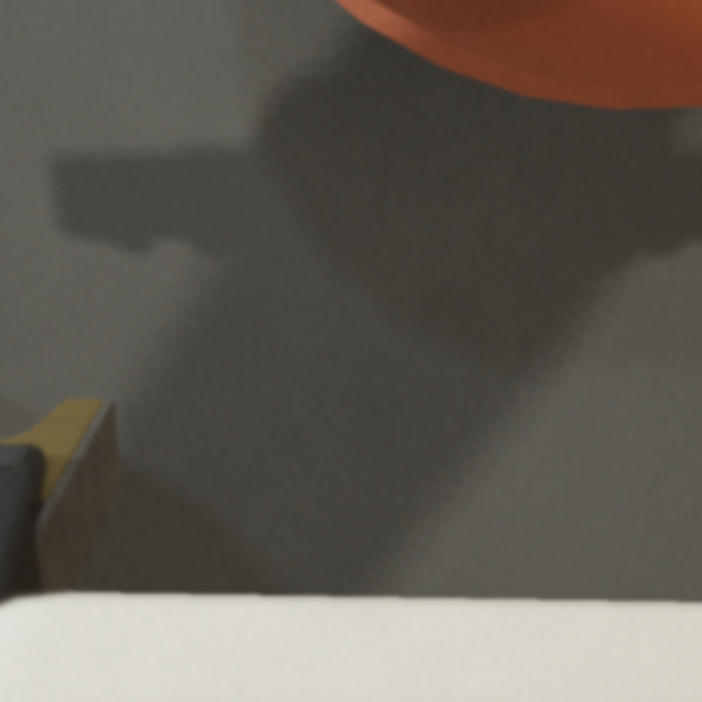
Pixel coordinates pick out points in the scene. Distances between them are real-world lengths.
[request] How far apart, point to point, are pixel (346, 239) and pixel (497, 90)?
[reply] 43 millimetres
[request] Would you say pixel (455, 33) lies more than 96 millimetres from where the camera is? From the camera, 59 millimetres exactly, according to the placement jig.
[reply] no
